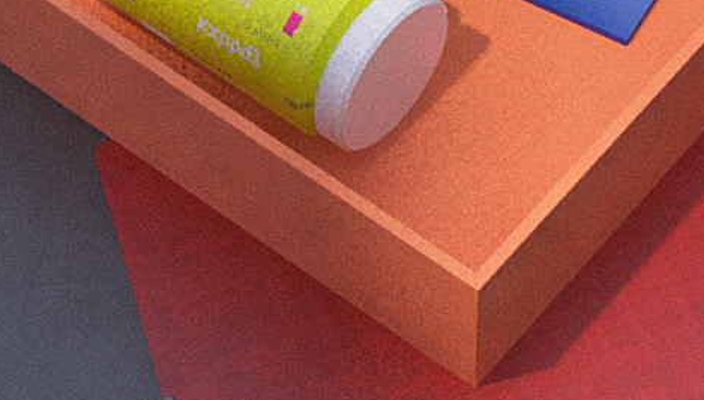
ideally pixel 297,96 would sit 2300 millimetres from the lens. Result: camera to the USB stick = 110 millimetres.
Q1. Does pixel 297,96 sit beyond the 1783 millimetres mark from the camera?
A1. no

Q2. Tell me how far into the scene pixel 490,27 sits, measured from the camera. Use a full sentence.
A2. In camera coordinates, pixel 490,27 has a depth of 1210 millimetres.

